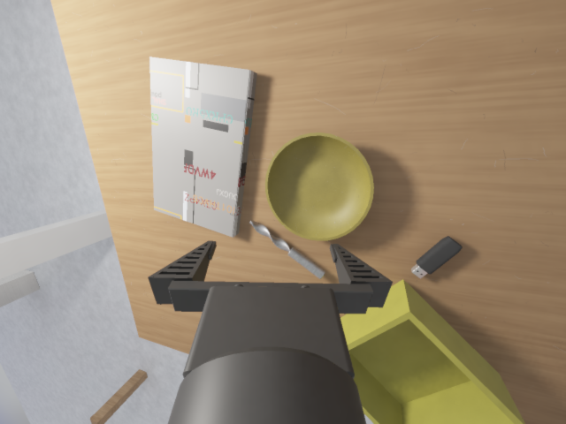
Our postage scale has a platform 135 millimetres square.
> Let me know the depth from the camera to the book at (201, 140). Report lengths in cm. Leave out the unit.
29.7
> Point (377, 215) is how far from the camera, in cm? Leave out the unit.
26.5
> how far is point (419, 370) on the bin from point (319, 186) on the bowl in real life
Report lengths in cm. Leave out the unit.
26.3
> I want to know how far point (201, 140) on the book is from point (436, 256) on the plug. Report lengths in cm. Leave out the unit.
29.7
